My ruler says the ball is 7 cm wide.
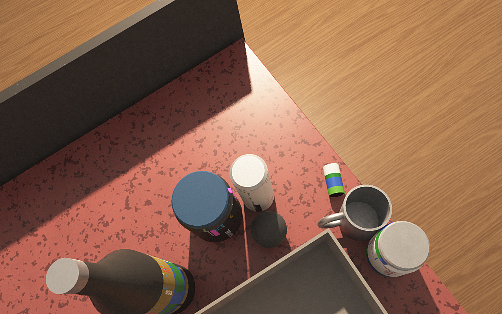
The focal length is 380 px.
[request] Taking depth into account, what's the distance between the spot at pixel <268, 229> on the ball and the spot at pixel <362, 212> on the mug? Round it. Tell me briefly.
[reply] Straight line: 20 cm.
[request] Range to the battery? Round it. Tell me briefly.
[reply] The camera is 79 cm from the battery.
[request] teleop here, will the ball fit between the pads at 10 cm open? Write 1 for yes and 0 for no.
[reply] 1
